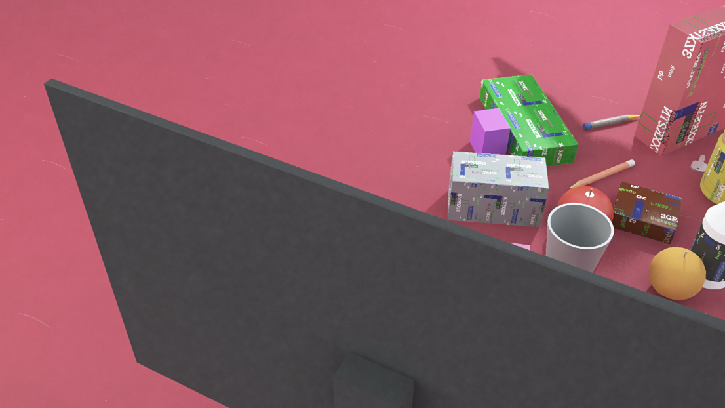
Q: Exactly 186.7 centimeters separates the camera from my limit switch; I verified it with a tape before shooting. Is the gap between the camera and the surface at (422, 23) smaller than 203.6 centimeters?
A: Yes.
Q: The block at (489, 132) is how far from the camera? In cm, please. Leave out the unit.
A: 114.1
